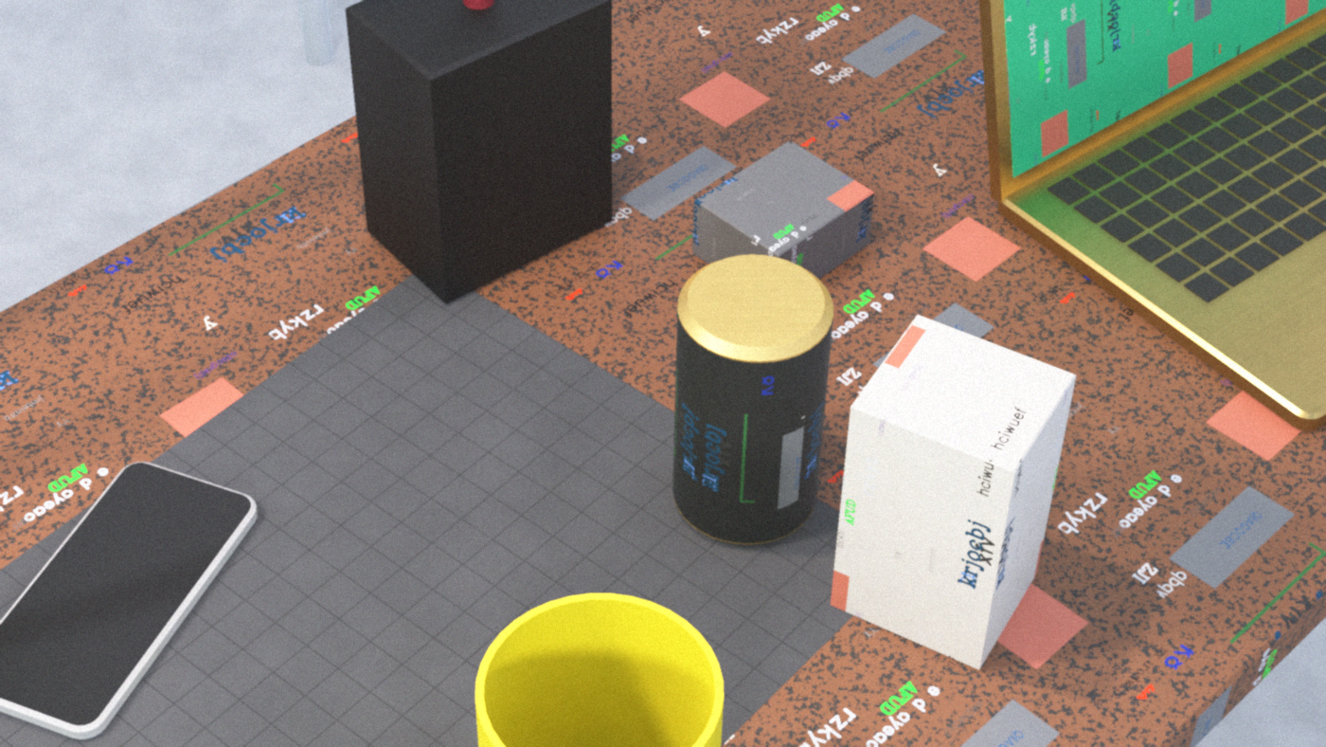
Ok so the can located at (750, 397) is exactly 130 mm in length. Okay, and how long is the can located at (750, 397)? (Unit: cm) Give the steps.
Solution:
Actual size ≈ 13.0 cm (your figure)
Answer: 13.0 cm
